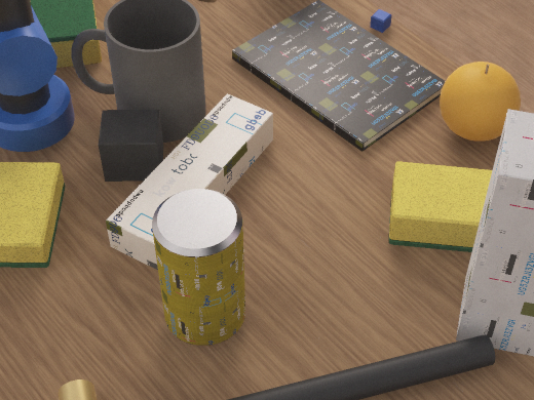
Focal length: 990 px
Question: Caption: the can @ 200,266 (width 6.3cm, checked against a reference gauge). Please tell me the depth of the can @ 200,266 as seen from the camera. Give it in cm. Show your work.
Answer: Physical size ≈ 6.3 cm (given)
Edge pixels: (158, 268), (244, 265)
Apparent size = √((244 − 158)² + (268 − 265)²) = 86 px
Distance = focal length × physical size / apparent size = 990 × 6.3 / 86 = 72.5 cm
